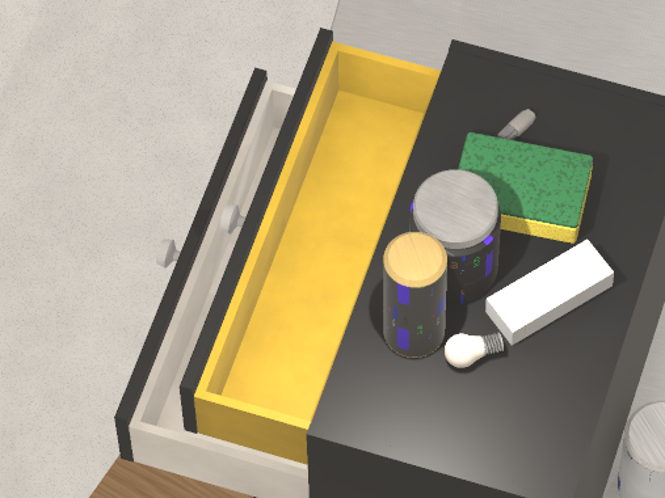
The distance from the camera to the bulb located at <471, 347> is 2.86 m.
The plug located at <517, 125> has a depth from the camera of 2.98 m.
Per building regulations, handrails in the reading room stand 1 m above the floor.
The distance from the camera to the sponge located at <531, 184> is 2.93 m.
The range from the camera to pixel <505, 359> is 2.88 m.
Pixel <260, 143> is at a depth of 3.19 m.
